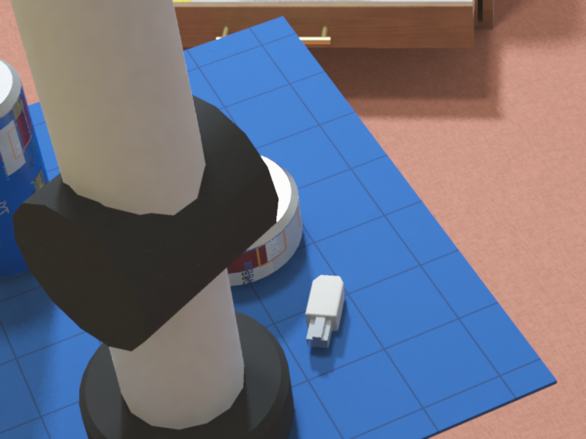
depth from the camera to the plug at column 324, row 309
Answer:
0.865 m from the camera.
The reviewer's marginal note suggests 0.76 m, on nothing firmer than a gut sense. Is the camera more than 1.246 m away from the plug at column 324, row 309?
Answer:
no
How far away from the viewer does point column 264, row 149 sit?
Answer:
Roughly 0.981 m from the viewpoint.
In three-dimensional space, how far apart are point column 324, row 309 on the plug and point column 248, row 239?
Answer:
Roughly 0.148 m in a straight line.
